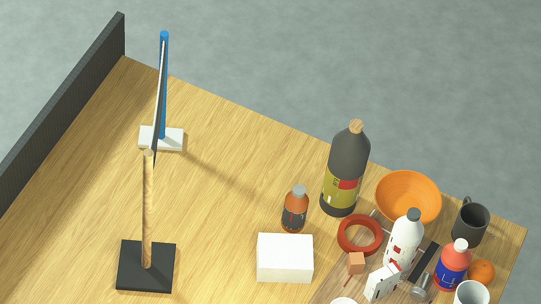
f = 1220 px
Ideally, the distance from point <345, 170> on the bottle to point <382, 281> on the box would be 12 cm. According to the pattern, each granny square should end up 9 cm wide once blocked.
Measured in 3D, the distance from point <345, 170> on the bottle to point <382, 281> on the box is 26 cm.
